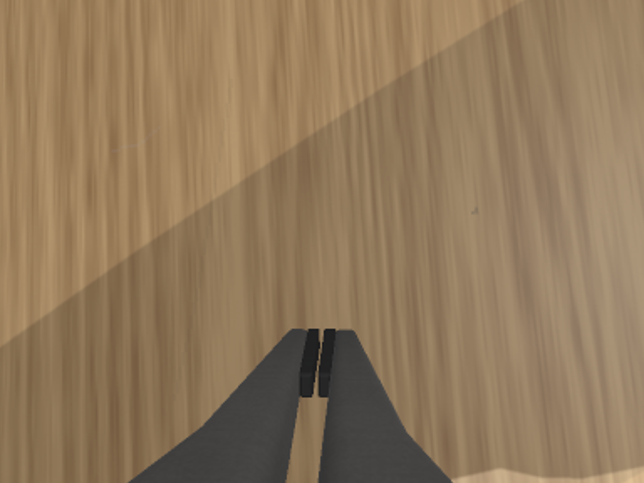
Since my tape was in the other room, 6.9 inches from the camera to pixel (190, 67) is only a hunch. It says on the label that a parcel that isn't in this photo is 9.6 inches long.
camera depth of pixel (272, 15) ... 6.3 inches.
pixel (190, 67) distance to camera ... 6.4 inches.
